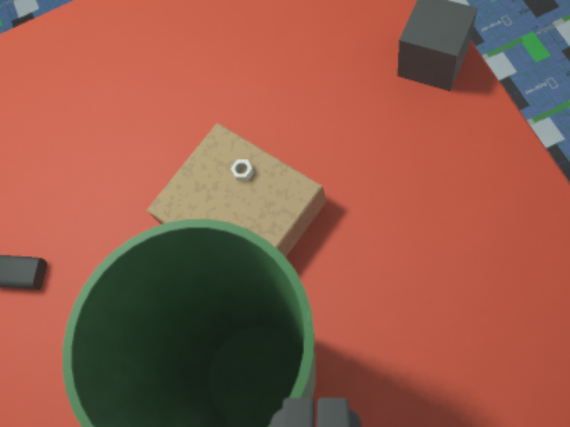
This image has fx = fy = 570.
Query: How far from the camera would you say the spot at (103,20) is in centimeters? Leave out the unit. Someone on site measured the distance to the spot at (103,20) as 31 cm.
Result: 31
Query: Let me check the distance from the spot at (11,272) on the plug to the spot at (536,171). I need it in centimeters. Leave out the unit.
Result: 23.2
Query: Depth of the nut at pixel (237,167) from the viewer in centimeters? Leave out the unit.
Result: 24.2
